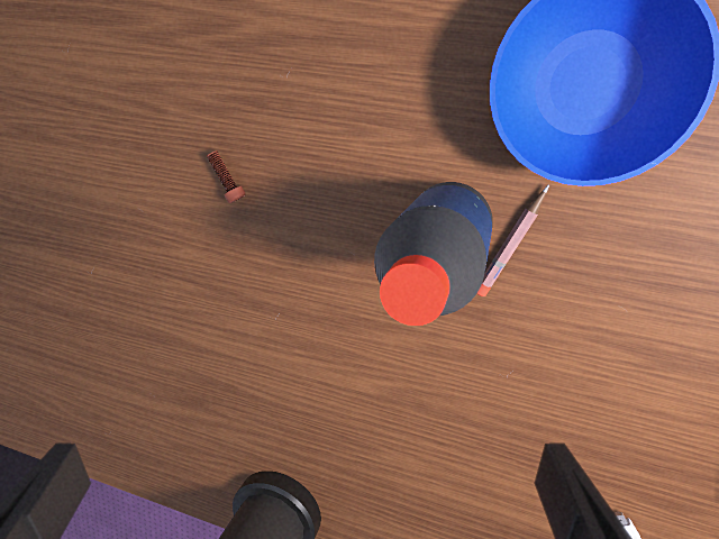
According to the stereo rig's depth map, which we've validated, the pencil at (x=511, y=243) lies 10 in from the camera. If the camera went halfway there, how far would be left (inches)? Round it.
5 in
